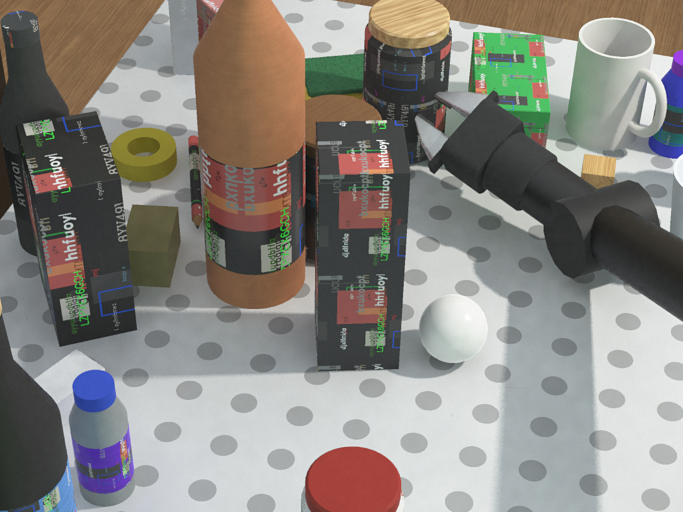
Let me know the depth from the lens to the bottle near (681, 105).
137.1 centimetres.
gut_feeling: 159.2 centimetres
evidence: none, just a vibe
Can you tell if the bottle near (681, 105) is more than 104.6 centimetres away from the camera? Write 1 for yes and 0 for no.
1
